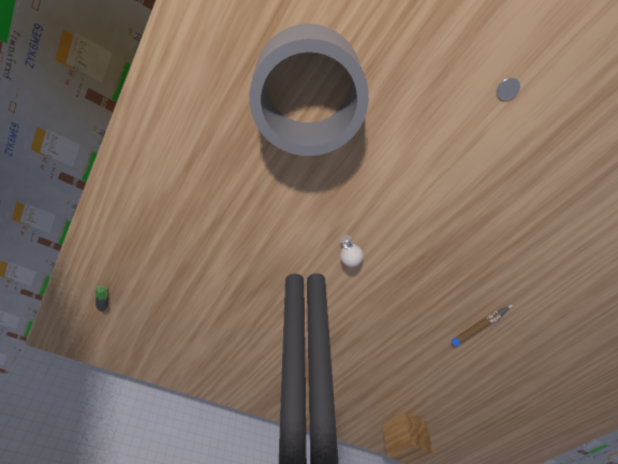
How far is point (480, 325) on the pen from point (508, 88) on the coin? Point (480, 325) on the pen and point (508, 88) on the coin are 32.7 cm apart.
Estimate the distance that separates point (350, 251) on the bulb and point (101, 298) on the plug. Point (350, 251) on the bulb and point (101, 298) on the plug are 31.4 cm apart.
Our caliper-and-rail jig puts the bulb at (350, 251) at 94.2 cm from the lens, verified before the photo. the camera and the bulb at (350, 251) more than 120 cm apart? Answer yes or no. No.
